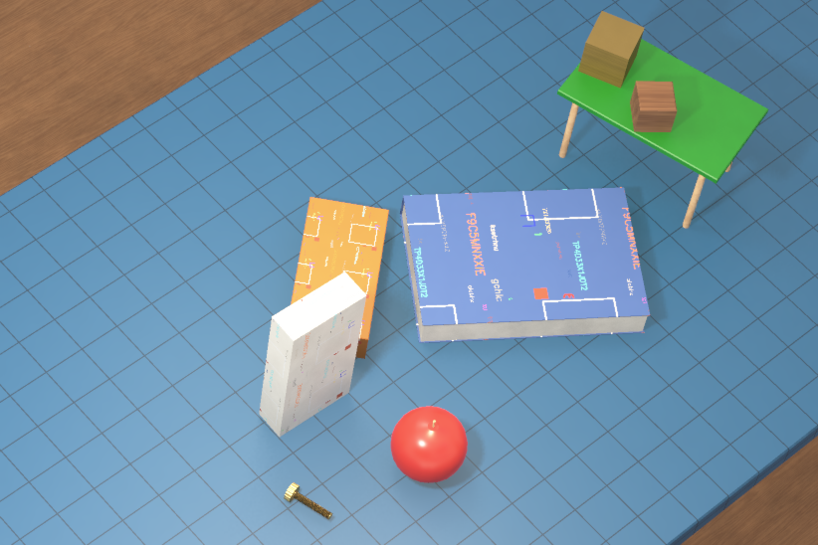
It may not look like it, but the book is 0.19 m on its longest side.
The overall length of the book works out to 0.19 m.
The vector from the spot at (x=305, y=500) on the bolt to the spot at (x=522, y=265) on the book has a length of 0.28 m.
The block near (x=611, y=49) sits 2.28 m from the camera.
